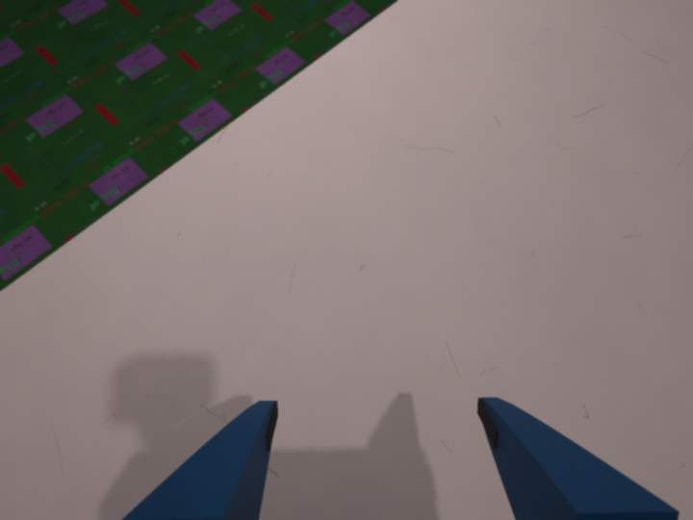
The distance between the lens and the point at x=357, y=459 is 23.8 cm.
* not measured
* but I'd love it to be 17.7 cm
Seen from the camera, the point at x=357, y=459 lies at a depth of 23.8 cm.
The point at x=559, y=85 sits 33.7 cm from the camera.
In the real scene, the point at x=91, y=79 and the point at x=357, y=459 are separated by 145.7 cm, point to point.
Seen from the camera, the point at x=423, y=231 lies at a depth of 28.8 cm.
